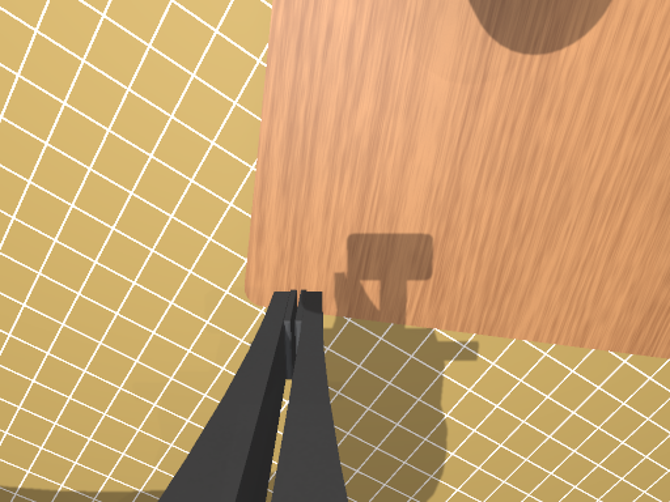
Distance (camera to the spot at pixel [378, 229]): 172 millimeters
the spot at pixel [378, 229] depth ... 172 millimeters
